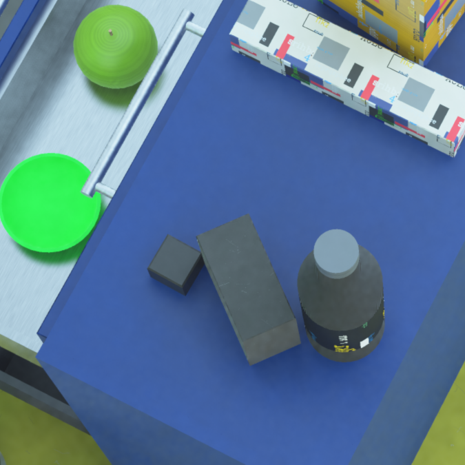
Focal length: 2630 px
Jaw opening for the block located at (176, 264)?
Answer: Measured across, the block located at (176, 264) comes to 0.03 m.
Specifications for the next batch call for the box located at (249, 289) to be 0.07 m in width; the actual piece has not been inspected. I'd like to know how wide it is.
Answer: Edge to edge, the box located at (249, 289) spans 0.04 m.
